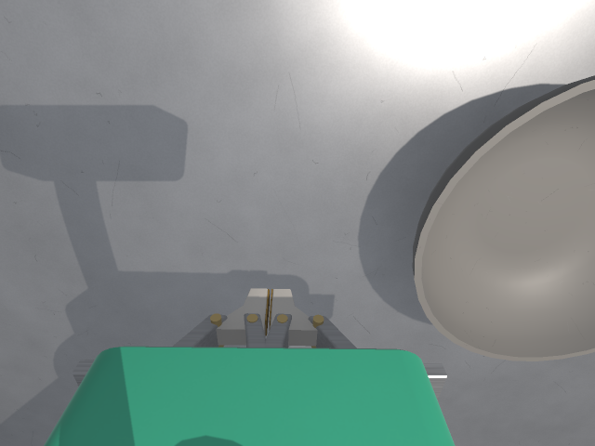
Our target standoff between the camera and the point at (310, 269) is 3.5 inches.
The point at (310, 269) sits 7.6 inches from the camera.
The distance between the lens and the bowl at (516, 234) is 6.9 inches.
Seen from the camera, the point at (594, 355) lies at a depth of 8.9 inches.
